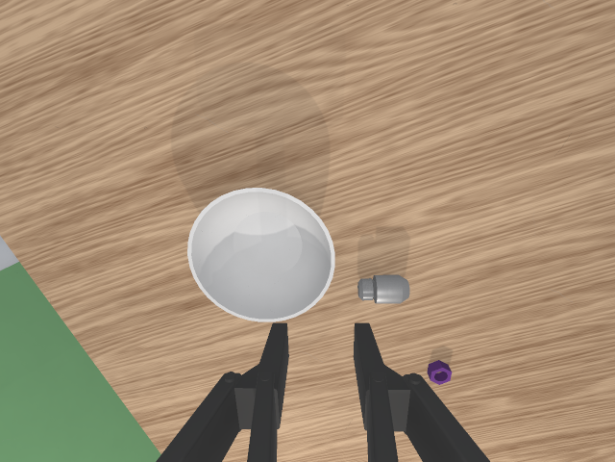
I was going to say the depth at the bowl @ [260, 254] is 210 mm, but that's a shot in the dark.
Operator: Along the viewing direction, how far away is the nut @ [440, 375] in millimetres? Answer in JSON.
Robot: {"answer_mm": 308}
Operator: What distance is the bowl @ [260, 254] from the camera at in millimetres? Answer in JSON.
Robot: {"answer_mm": 268}
